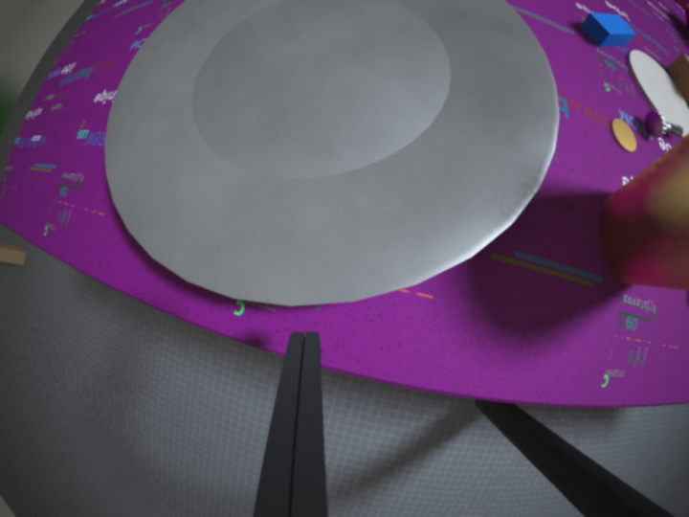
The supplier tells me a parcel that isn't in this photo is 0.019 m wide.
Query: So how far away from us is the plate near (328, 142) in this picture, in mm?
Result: 124 mm.
